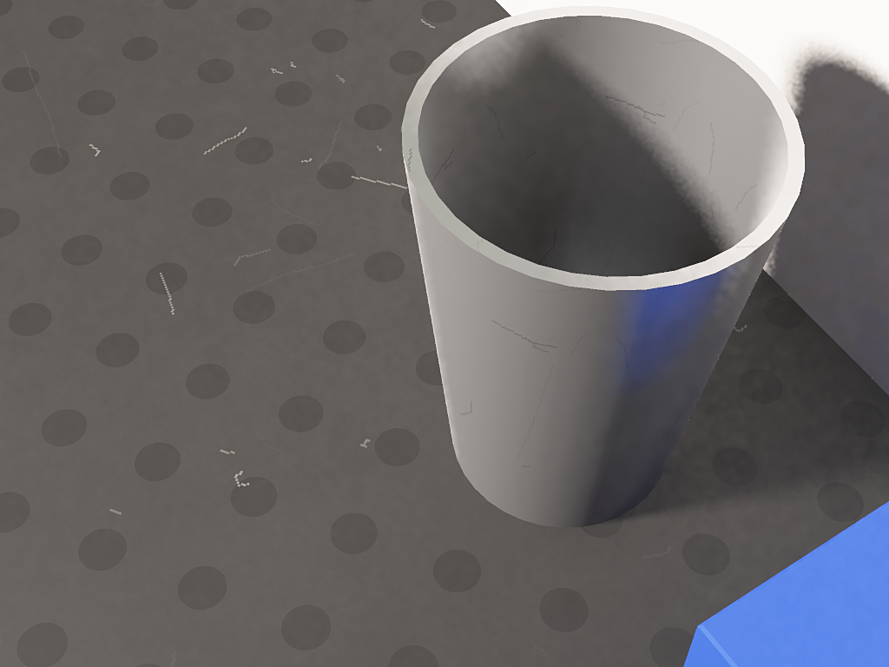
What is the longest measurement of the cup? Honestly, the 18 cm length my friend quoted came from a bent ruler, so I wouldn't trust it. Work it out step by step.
Distance from the camera ≈ 30.2 cm
Endpoints: (455, 450), (667, 18)
Span in the image = √((667 − 455)² + (450 − 18)²) = 481 px
Focal length ≈ 1420 px
Real span = distance from the camera × span in the image / focal length = 30.2 × 481 / 1420 = 10.2 cm
